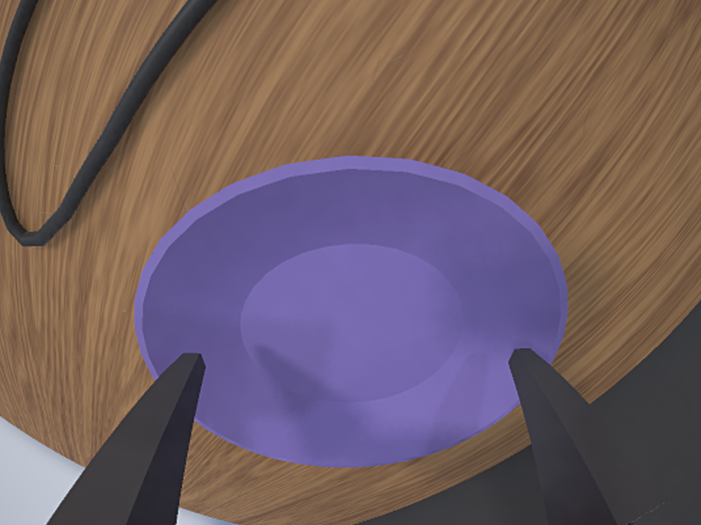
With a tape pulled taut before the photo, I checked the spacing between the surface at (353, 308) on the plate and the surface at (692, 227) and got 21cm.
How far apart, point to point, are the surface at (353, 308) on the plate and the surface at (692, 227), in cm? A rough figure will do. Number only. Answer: 21
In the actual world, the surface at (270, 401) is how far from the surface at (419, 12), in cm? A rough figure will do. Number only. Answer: 19
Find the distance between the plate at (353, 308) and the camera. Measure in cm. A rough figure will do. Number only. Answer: 15
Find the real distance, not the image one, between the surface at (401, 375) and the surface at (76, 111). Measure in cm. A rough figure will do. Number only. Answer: 20
